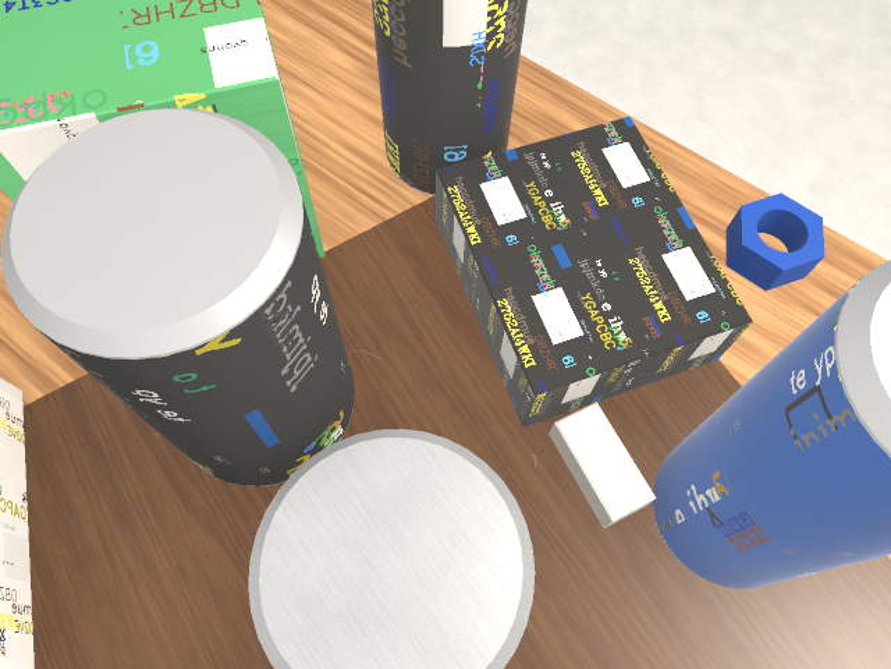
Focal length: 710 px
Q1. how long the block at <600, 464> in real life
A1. About 38 millimeters

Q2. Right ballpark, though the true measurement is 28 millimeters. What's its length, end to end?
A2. 28 millimeters

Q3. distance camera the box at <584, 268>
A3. About 184 millimeters

